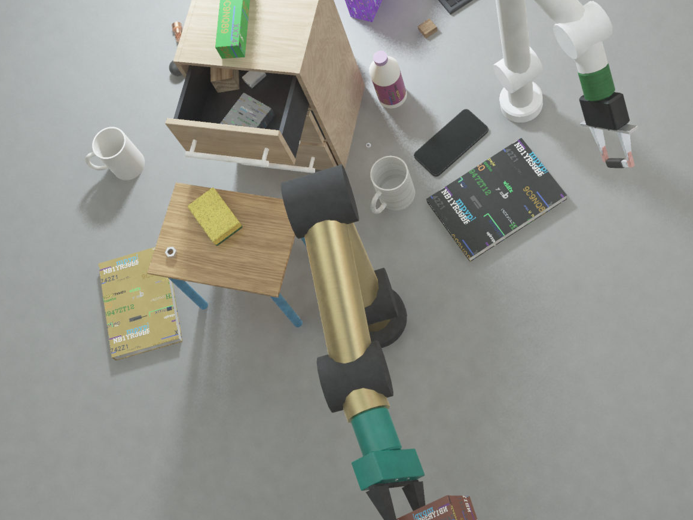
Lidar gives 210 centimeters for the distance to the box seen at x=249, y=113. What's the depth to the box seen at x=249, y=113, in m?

2.1m.

